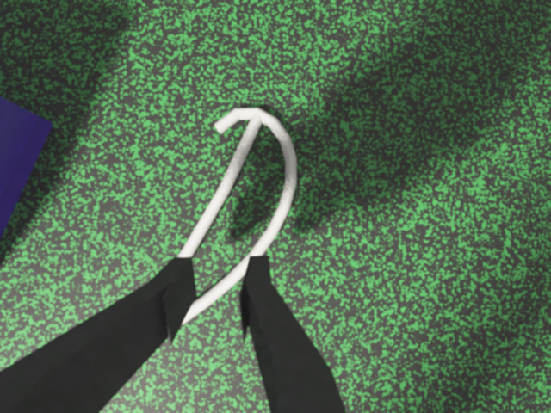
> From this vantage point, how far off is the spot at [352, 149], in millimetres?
166
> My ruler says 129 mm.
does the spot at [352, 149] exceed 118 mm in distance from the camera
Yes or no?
Yes.
